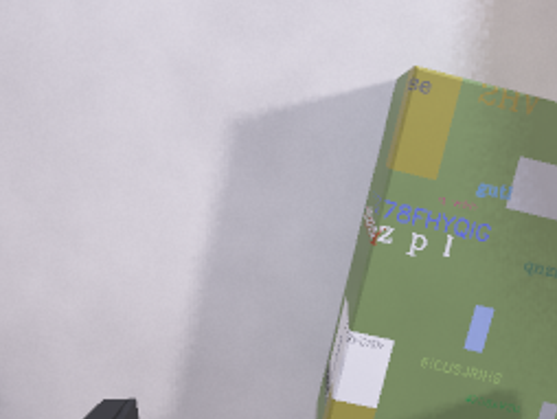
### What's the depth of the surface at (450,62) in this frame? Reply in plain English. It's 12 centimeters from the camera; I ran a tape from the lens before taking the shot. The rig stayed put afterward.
The camera sees the surface at (450,62) at a depth of 12 centimeters.

